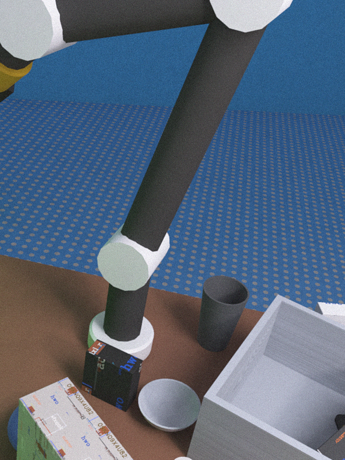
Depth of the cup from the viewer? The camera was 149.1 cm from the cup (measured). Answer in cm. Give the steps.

Distance ≈ 149.1 cm (given)
There's nothing to calculate: the depth is 149.1 cm.
